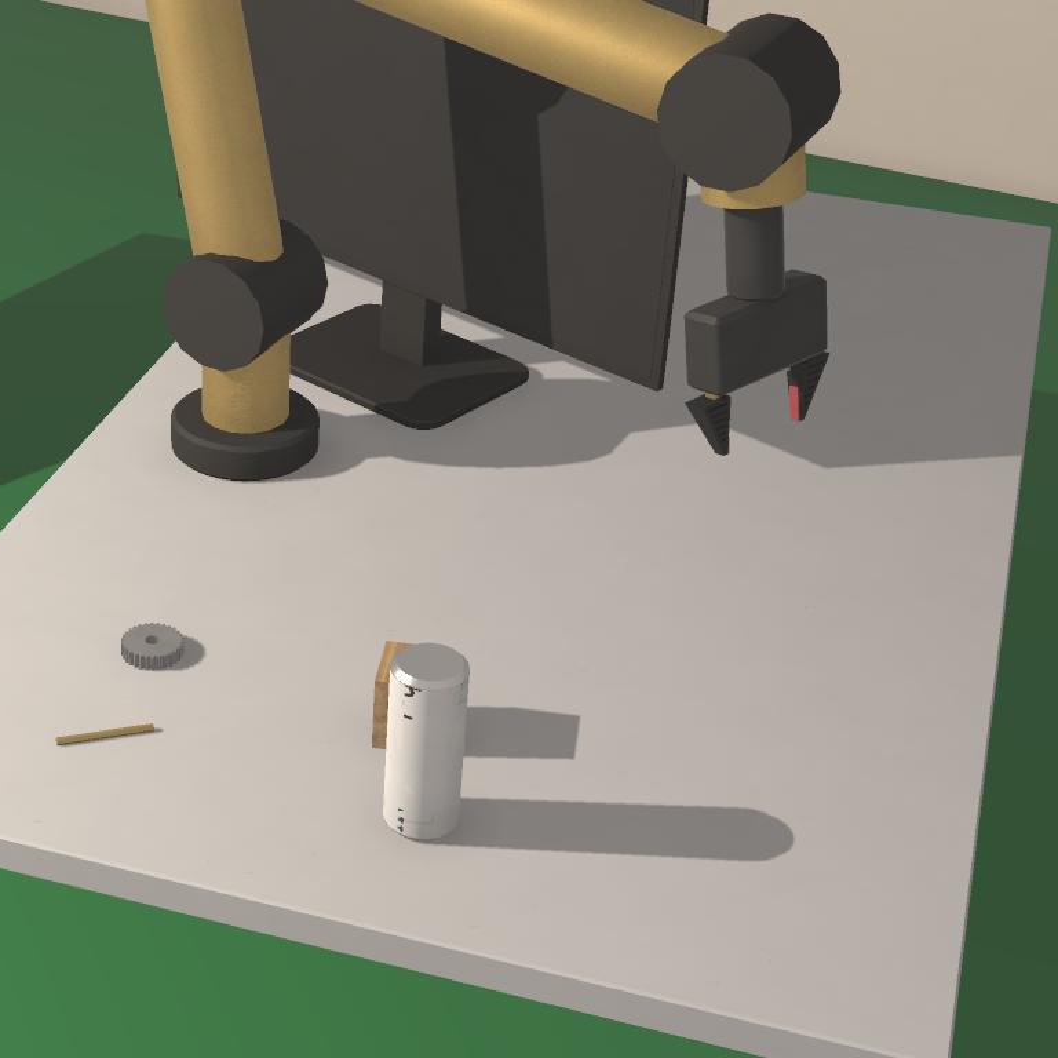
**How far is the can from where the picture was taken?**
4.7 feet.

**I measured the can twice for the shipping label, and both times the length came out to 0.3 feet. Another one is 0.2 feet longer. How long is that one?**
0.5 feet.

